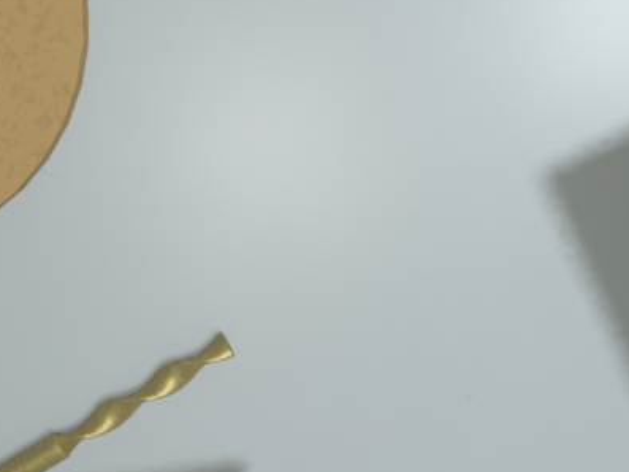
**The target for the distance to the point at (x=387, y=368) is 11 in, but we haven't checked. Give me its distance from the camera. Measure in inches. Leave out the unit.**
6.1

